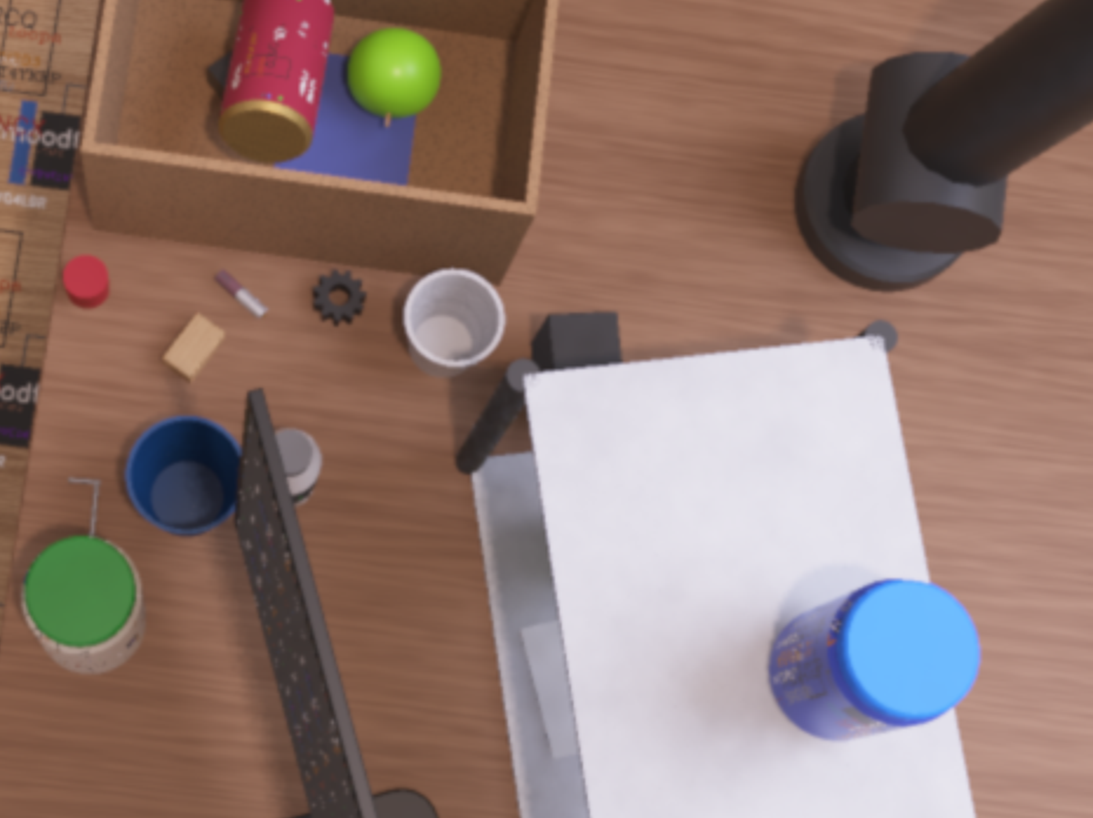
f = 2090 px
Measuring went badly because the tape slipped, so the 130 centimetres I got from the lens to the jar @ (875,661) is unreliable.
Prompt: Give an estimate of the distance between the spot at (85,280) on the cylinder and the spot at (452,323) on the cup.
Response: 26.7 centimetres

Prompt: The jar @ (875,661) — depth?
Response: 108 centimetres

